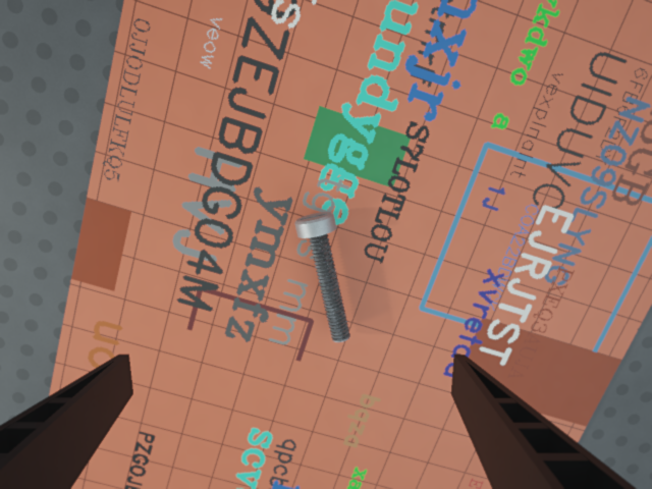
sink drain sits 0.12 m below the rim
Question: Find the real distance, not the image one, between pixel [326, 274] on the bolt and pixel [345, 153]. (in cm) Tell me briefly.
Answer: About 7cm apart.

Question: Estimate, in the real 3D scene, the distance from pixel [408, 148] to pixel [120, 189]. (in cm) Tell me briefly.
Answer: Looks like 16.8cm.

